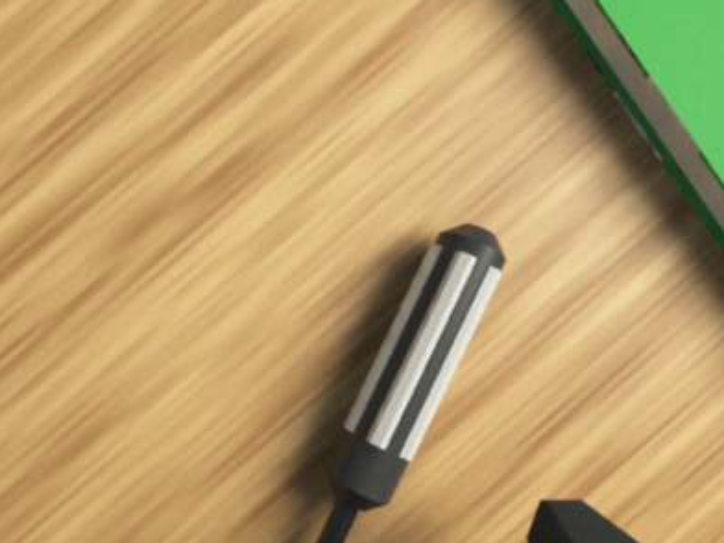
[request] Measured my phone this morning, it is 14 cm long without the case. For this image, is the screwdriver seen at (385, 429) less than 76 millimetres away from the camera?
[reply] No.
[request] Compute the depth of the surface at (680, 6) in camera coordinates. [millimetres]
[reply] 120 millimetres.
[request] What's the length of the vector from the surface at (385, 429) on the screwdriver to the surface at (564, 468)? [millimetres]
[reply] 36 millimetres.
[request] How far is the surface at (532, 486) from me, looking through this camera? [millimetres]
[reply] 124 millimetres.
